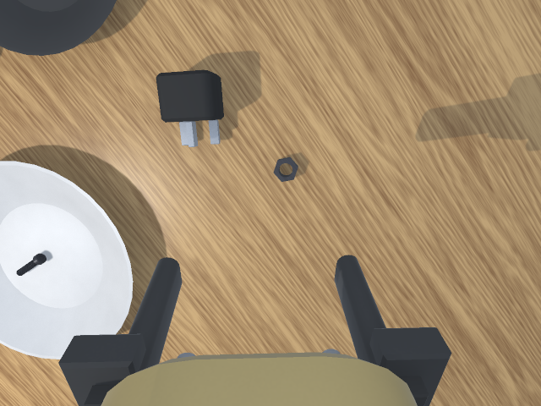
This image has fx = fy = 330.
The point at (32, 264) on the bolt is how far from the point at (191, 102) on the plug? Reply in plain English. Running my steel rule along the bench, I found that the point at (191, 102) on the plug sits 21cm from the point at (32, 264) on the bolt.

The segment joining the point at (191, 102) on the plug and the point at (32, 264) on the bolt has a length of 21cm.

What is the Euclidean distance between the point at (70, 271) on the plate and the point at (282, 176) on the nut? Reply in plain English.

A straight line from the point at (70, 271) on the plate to the point at (282, 176) on the nut would be 21cm long.

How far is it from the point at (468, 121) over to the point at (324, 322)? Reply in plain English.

The direct distance between the point at (468, 121) and the point at (324, 322) works out to 19.2cm.

